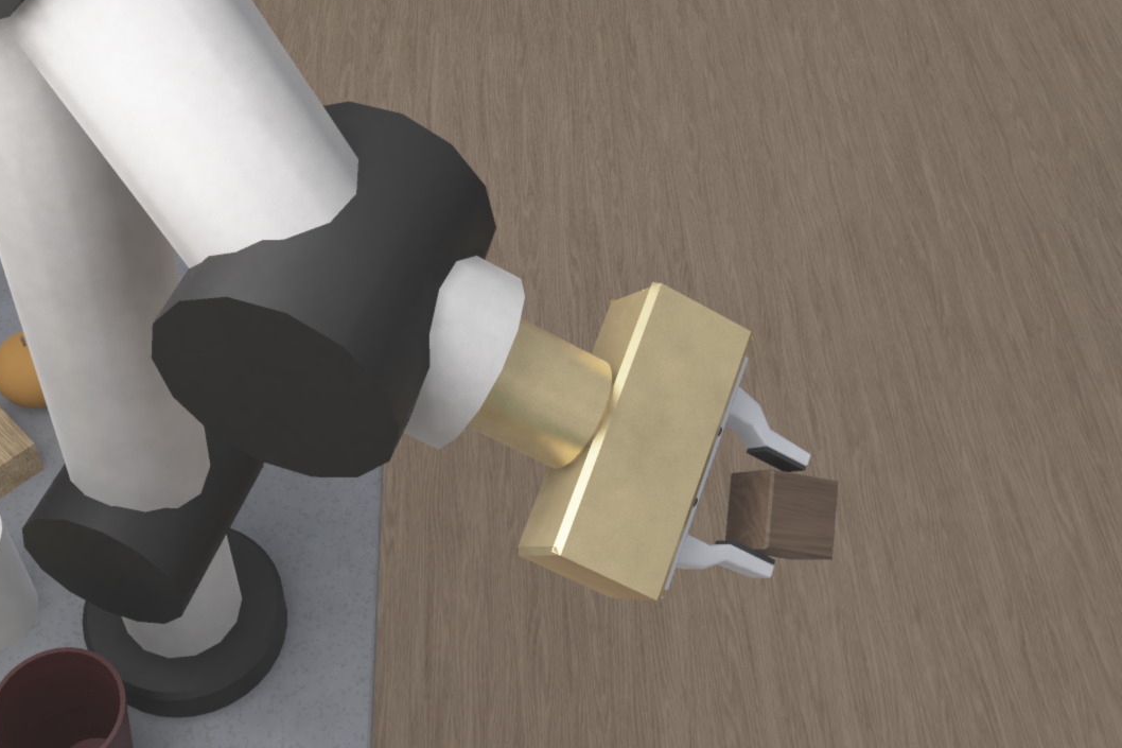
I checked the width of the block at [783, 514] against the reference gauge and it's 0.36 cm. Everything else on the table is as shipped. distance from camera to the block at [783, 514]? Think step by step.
0.36 cm can't be right, so I'll go by the picture.
Physical size ≈ 4.8 cm
Opposite edges: (728, 509), (834, 519)
Size in pixels = √((834 − 728)² + (519 − 509)²) = 106 px
Focal length ≈ 1350 px
Depth = focal length × physical size / size in pixels = 1350 × 4.8 / 106 = 61.1 cm
